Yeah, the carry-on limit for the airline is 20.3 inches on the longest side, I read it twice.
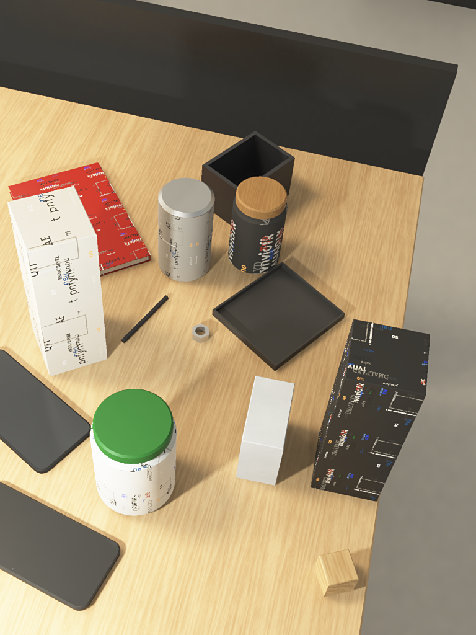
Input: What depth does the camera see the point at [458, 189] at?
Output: Looks like 89.3 inches.
